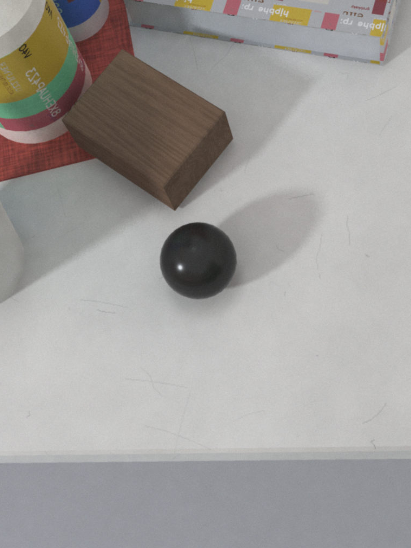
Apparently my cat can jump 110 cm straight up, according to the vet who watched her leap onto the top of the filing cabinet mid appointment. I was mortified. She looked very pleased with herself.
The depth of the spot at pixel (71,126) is 52.2 cm.
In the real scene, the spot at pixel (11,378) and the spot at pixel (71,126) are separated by 13.9 cm, point to point.
